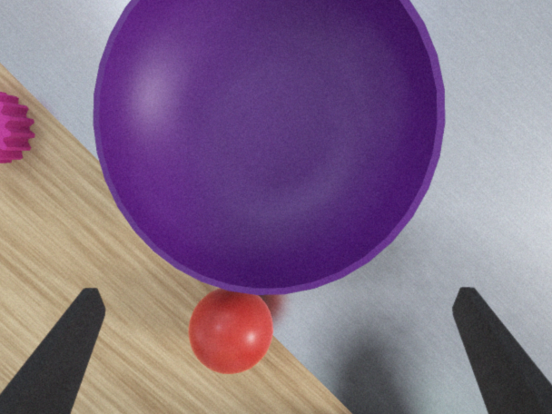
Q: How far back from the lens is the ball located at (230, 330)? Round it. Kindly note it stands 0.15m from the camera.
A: 0.15m
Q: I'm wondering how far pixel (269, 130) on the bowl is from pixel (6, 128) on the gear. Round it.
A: 0.12m
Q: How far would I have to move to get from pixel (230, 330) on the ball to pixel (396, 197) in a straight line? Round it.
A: 0.08m
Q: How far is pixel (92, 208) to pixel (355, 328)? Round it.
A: 0.14m
